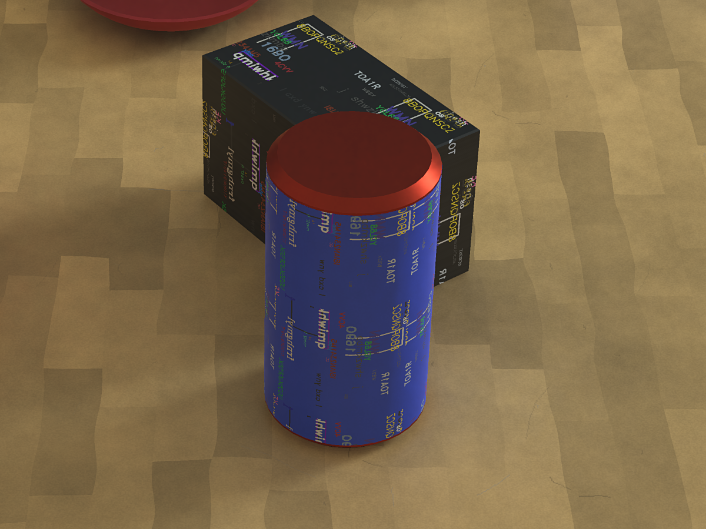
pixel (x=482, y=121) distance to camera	102 cm.
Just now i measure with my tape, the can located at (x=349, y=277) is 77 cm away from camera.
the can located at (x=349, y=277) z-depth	77 cm.
